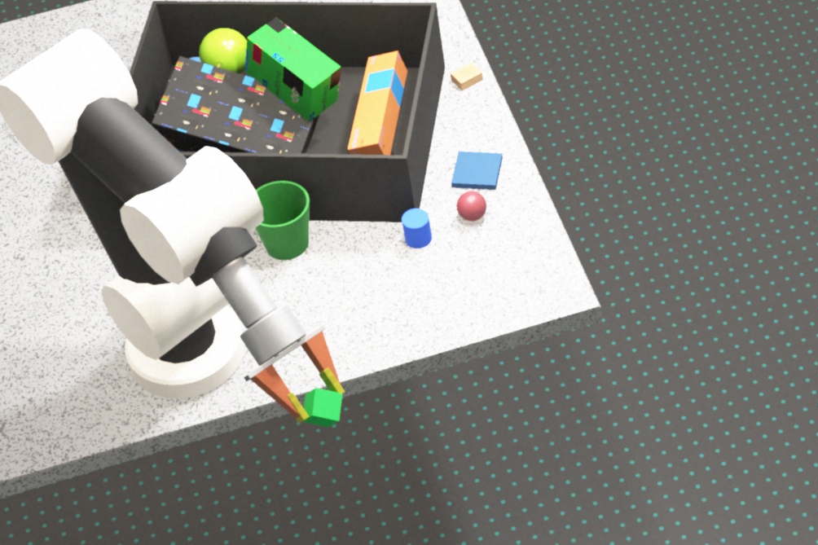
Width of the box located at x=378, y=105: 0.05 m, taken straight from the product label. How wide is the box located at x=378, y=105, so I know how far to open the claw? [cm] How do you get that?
True span ≈ 5.0 cm (your figure)
No estimate is needed, so the answer is 5.0 cm.
